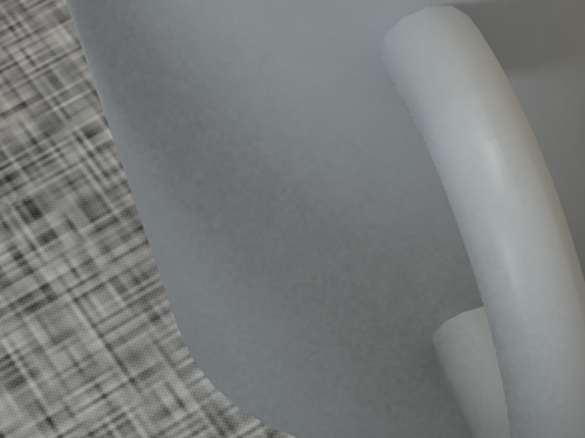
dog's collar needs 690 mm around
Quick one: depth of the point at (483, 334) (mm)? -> 230 mm
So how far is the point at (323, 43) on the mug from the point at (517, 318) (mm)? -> 35 mm
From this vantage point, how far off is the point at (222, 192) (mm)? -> 218 mm
